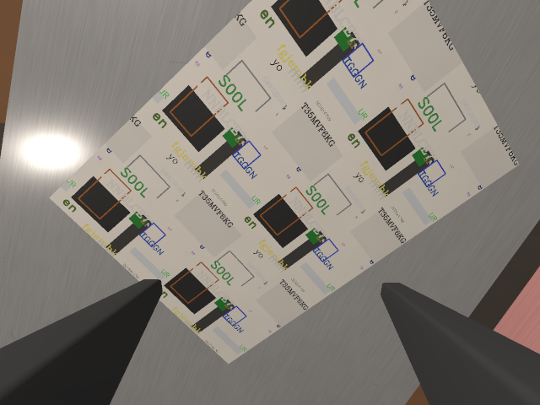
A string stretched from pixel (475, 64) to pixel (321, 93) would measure 10.7 centimetres.
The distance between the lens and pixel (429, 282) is 21.1 centimetres.
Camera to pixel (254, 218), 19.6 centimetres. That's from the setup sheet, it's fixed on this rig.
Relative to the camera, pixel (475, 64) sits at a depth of 16.9 centimetres.
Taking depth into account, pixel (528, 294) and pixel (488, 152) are 44.1 centimetres apart.
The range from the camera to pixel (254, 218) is 19.6 centimetres.
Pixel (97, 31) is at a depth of 16.3 centimetres.
